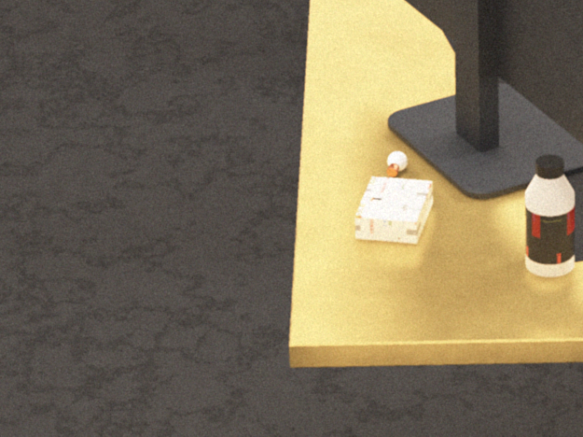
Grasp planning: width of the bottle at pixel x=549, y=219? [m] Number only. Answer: 0.05
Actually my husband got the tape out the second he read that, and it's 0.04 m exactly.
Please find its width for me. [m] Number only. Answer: 0.04
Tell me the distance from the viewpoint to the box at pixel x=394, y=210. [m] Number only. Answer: 2.82
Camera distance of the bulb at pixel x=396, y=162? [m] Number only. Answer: 2.91
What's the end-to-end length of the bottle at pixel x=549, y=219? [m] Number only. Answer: 0.1
